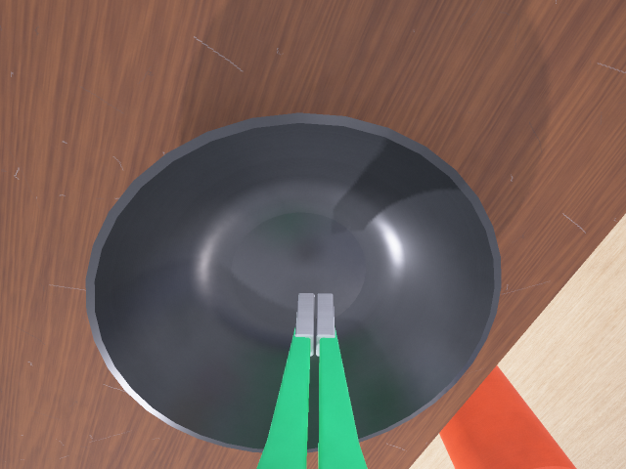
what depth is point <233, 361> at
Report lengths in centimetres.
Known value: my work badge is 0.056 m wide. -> 17.9 cm
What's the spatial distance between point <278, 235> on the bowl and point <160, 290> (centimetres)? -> 6 cm
